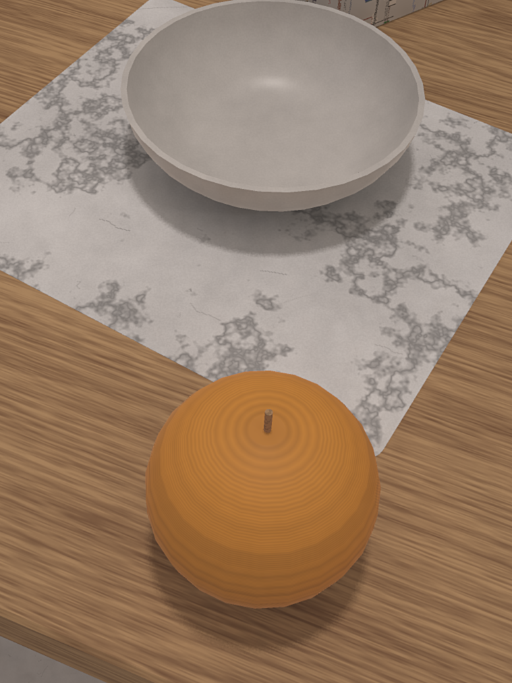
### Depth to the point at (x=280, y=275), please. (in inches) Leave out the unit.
17.8

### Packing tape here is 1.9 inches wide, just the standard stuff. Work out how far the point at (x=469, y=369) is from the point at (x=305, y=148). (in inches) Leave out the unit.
6

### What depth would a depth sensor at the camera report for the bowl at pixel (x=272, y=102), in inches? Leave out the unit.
20.5

